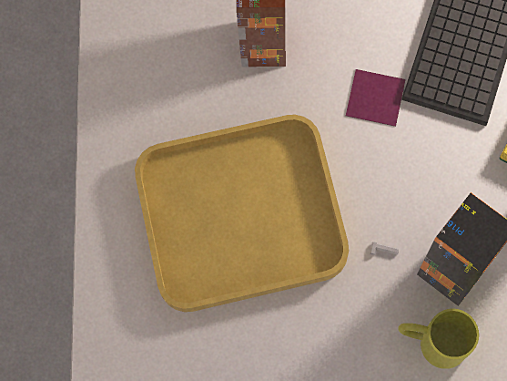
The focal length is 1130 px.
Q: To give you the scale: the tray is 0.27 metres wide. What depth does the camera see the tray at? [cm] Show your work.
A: True span ≈ 27.0 cm (given)
Endpoints: (147, 234), (334, 192)
Span in the image = √((334 − 147)² + (234 − 192)²) = 192 px
Depth = focal length × true span / span in the image = 1130 × 27.0 / 192 = 158.9 cm
